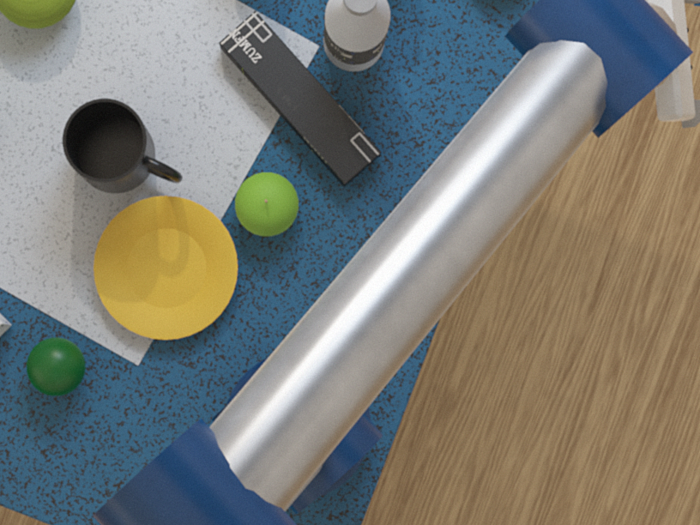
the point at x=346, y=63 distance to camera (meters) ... 1.9
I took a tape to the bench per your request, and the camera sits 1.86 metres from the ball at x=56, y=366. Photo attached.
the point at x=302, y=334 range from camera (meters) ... 1.5
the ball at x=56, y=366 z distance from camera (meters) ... 1.86
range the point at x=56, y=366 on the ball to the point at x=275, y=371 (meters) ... 0.44
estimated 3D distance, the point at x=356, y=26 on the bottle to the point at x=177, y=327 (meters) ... 0.35
